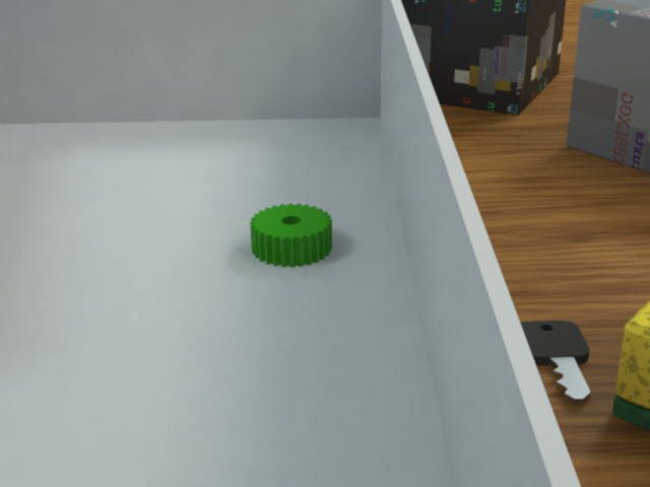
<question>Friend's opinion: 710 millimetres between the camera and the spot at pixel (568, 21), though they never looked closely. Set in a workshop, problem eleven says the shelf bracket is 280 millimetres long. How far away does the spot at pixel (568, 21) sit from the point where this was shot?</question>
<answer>673 millimetres</answer>
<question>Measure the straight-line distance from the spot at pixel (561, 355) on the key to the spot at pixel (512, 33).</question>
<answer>235 millimetres</answer>
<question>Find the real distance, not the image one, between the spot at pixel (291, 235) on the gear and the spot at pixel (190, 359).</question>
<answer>69 millimetres</answer>
